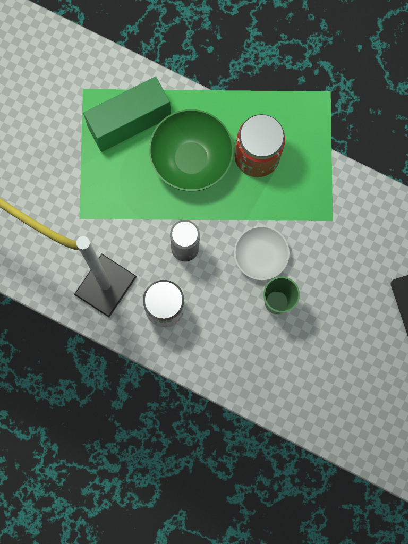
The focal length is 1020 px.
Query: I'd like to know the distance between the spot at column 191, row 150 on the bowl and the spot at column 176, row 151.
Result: They're about 0.03 metres apart.
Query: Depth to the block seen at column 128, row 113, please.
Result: It's about 1.89 metres away.
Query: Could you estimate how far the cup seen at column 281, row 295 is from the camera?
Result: It's about 1.92 metres away.
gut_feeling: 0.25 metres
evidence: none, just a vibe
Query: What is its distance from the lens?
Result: It's about 1.92 metres away.
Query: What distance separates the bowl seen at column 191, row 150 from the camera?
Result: It's roughly 1.97 metres from the lens.
